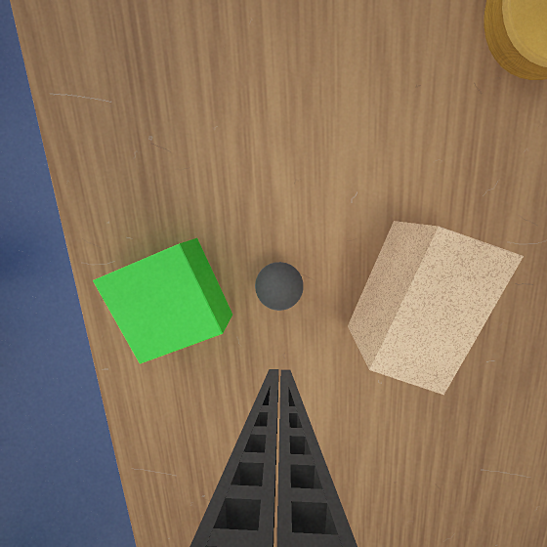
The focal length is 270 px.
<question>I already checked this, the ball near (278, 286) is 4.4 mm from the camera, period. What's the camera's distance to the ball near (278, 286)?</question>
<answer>4.4 mm can't be right. It looks like about 206 mm.</answer>
